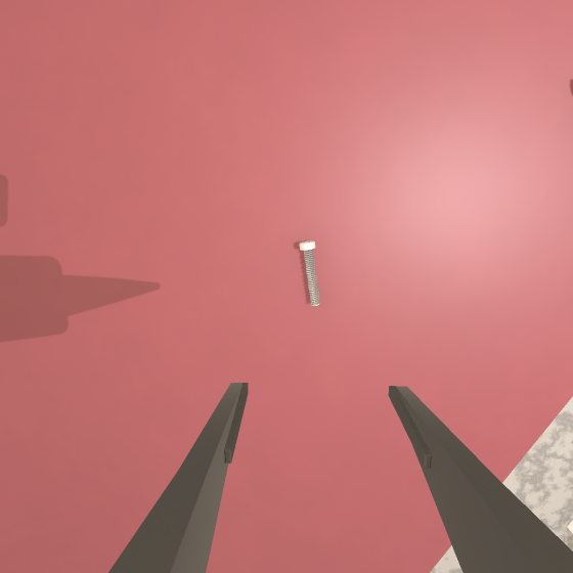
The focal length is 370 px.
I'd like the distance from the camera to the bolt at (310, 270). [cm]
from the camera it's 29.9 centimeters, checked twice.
29.9 centimeters
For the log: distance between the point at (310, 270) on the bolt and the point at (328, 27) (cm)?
17.7 centimeters
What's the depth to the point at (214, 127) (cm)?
28.1 centimeters
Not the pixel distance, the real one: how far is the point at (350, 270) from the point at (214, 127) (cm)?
15.5 centimeters
